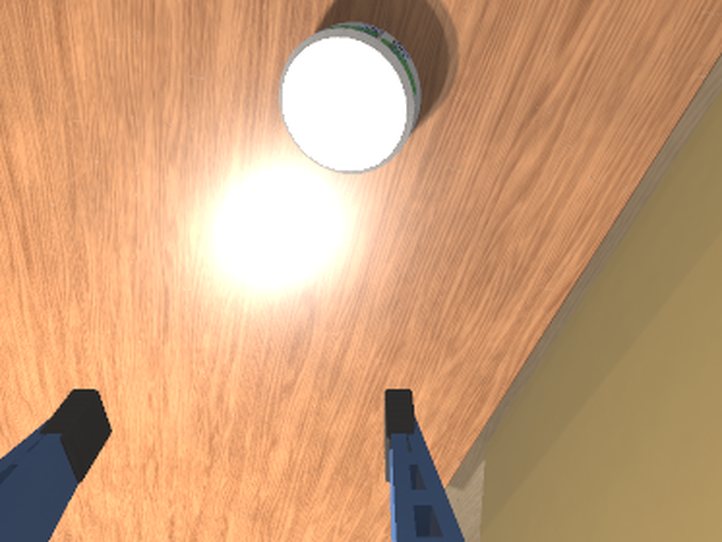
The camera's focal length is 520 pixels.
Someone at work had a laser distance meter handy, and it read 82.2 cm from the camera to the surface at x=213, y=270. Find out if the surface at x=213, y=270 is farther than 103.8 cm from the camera no
